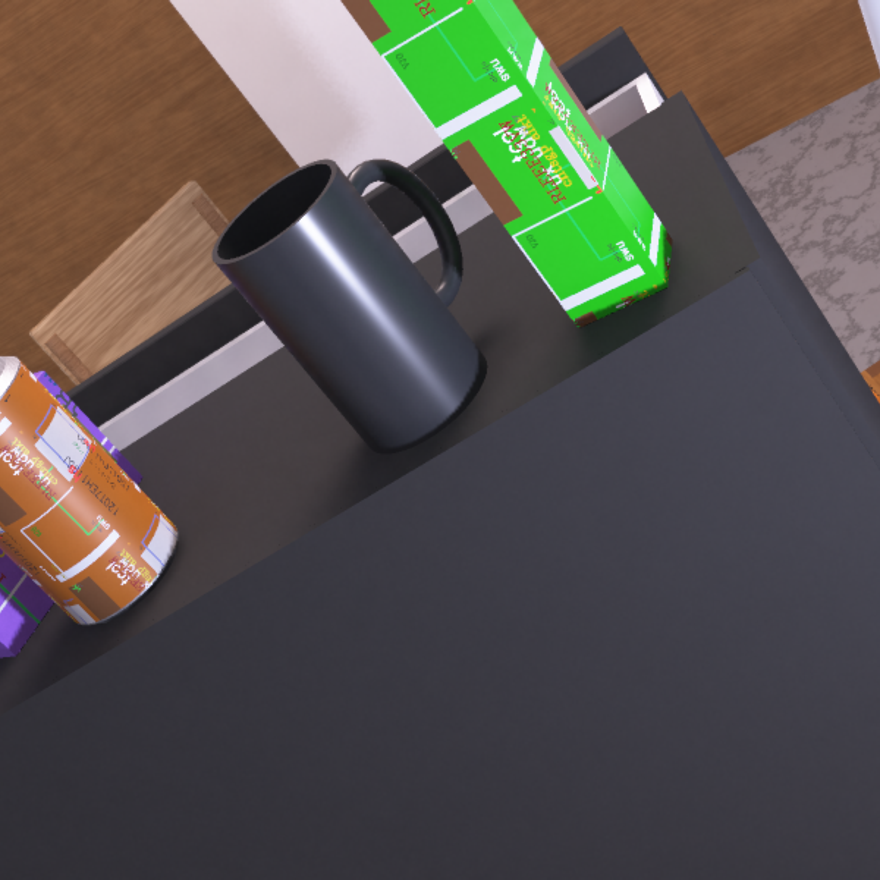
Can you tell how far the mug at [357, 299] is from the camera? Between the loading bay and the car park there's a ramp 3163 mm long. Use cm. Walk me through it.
Actual size ~ 12.8 cm
Edge pixels: (281, 177), (470, 402)
Size in pixels = sqrt((470 - 281)**2 + (402 - 177)**2) = 294 px
Focal length ~ 1640 px
Distance from the camera = focal length * actual size / size in pixels = 1640 * 12.8 / 294 = 71.4 cm
